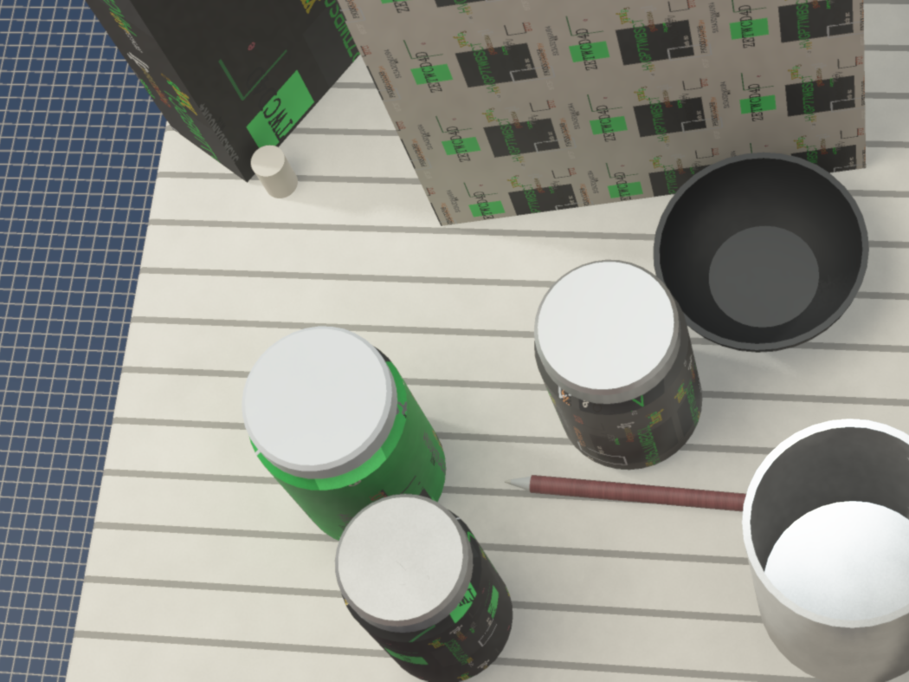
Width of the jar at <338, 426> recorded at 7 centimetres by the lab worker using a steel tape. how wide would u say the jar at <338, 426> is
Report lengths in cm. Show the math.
Physical size = 7.0 cm (from the question)
Answer: 7.0 cm
